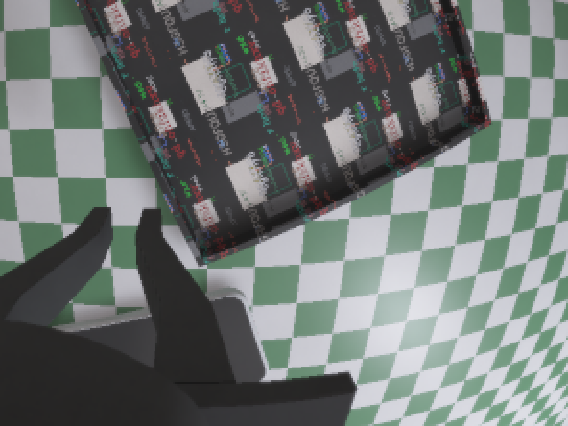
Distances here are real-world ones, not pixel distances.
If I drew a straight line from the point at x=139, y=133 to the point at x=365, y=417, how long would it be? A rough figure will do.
roughly 27 cm

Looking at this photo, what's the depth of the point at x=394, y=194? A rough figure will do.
roughly 23 cm

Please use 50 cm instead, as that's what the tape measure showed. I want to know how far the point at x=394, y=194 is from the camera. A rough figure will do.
50 cm

